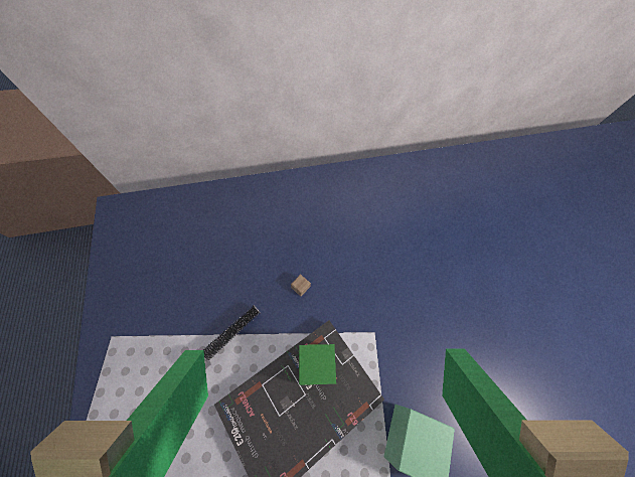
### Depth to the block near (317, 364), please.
Estimated at 358 millimeters.

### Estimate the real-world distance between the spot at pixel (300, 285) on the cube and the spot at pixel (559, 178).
Around 666 millimeters, point to point.

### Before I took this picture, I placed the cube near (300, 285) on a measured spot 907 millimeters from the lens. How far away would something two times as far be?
Going by the figure you gave, it's 1814 millimeters.

